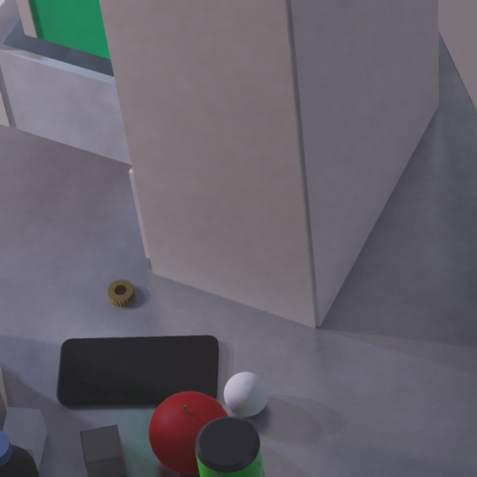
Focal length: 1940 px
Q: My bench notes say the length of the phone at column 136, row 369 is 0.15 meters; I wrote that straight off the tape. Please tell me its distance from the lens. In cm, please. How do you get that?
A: True size ≈ 15.0 cm (as stated)
Edge pixels: (58, 372), (217, 368)
Size in pixels = √((217 - 58)² + (372 - 368)²) = 159 px
Depth = focal length · true size / size in pixels = 1940 · 15.0 / 159 = 183.0 cm
